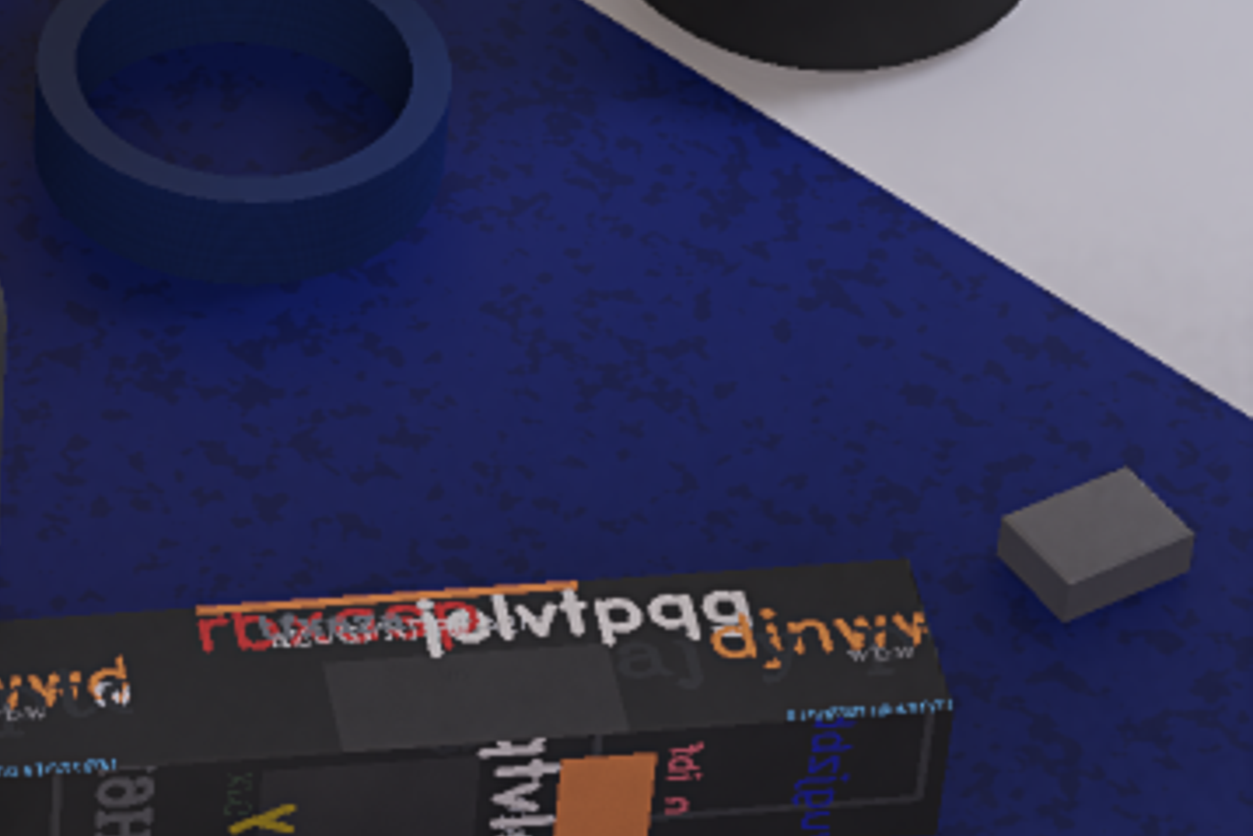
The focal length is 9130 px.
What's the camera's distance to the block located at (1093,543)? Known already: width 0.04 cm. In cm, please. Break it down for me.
0.04 cm can't be right, so I'll go by the picture.
Real size ≈ 3.6 cm
Edge pixels: (1019, 575), (1171, 512)
Apparent size = √((1171 − 1019)² + (575 − 512)²) = 165 px
Distance from the camera = focal length × real size ÷ apparent size = 9130 × 3.6 ÷ 165 = 199.2 cm
